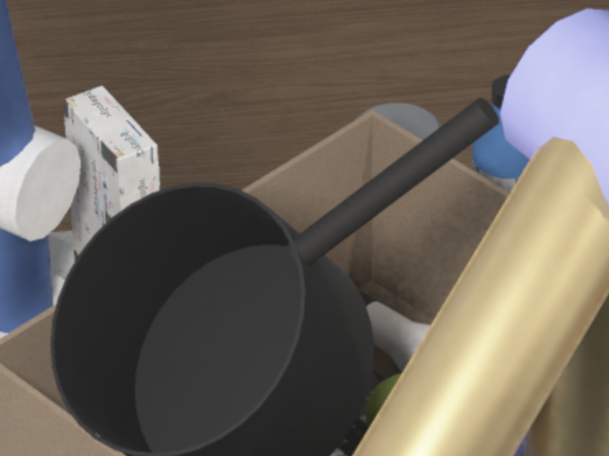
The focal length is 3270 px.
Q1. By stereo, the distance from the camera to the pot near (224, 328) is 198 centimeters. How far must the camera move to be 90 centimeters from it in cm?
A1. 108 centimeters

